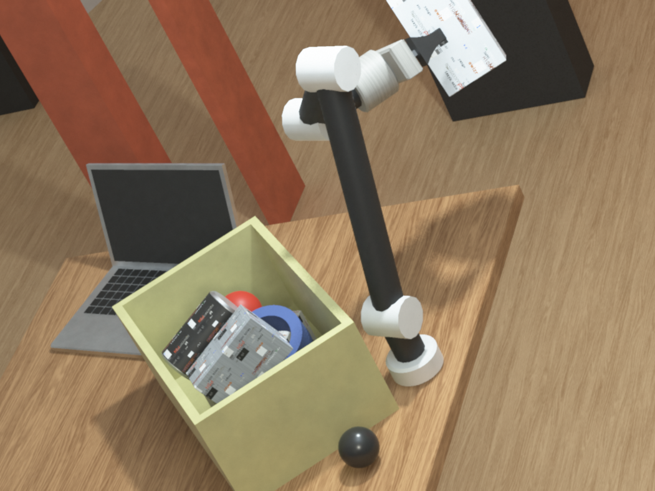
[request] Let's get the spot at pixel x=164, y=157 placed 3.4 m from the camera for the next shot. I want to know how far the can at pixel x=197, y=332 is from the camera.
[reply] 2.81 m
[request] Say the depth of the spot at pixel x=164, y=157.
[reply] 4.66 m
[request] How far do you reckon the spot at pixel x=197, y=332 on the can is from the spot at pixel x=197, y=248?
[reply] 0.45 m
